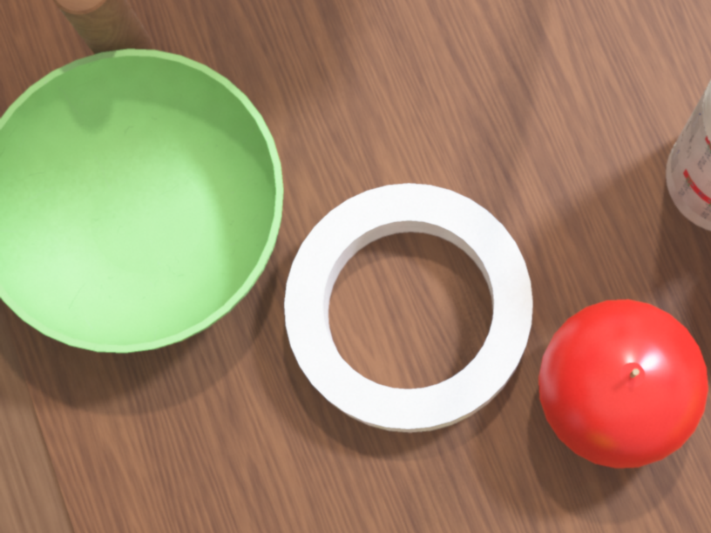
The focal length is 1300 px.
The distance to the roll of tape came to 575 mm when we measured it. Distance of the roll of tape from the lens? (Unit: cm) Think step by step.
Distance = 57.5 cm (as stated)
There's nothing to calculate: the depth is 57.5 cm.
